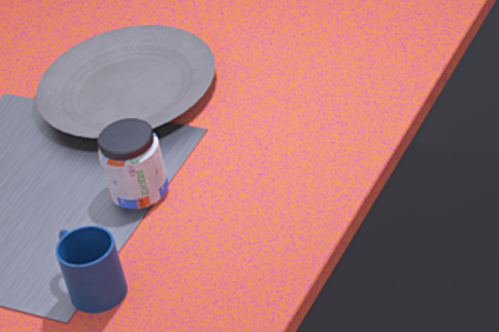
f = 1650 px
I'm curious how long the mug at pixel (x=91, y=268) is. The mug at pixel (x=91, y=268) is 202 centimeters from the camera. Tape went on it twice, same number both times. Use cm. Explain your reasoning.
Depth = 202.0 cm (given)
Endpoints: (79, 227), (103, 311)
Size in the image = sqrt((103 - 79)**2 + (311 - 227)**2) = 87 px
Physical size = depth * size in the image / focal length = 202.0 * 87 / 1650 = 10.7 cm
